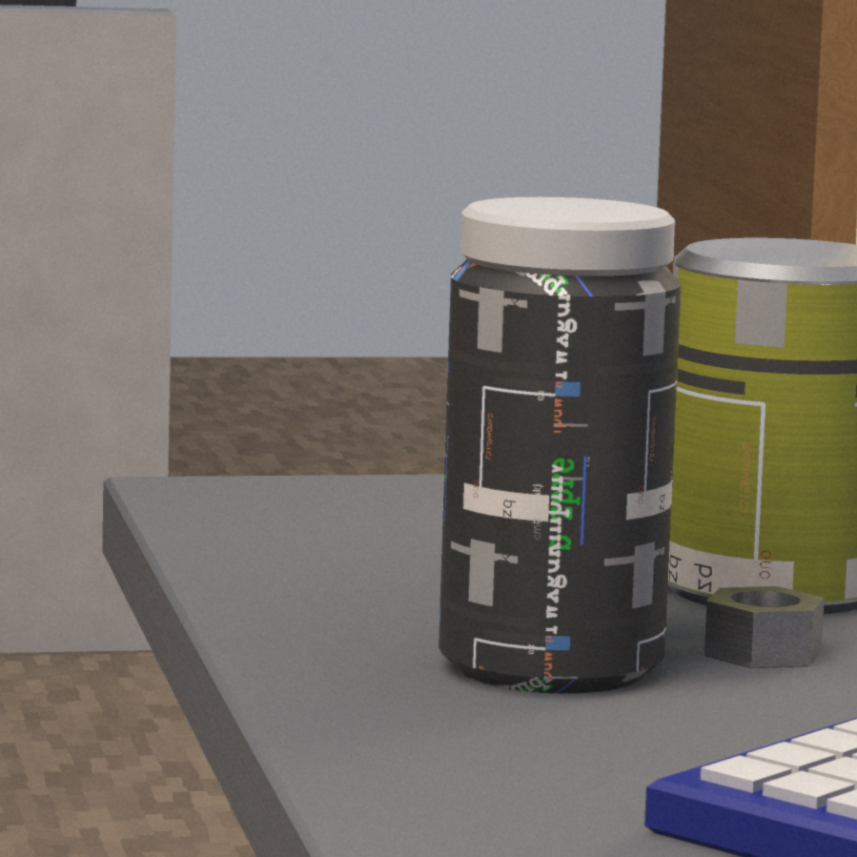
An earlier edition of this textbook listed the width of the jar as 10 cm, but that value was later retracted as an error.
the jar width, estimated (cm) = 6
